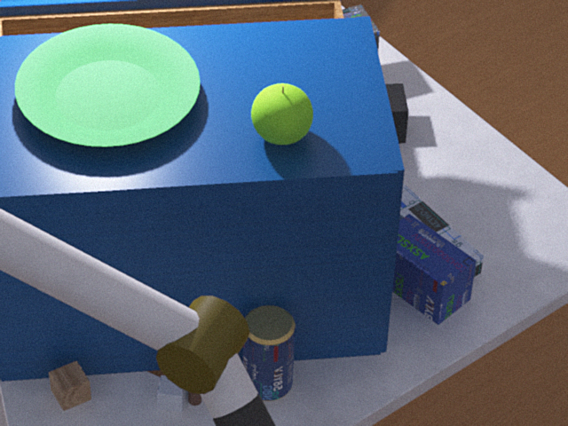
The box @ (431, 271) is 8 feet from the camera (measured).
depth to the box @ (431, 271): 8 feet
